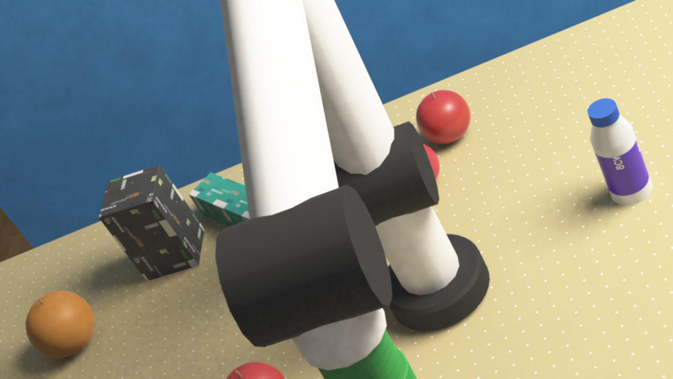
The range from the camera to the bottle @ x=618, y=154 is 1.249m.
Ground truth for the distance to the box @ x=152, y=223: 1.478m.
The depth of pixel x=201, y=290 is 1.489m.
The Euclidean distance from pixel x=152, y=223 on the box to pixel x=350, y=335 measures 0.686m.
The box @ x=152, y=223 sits 1.478m from the camera.
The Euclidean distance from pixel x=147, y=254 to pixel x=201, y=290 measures 0.086m.
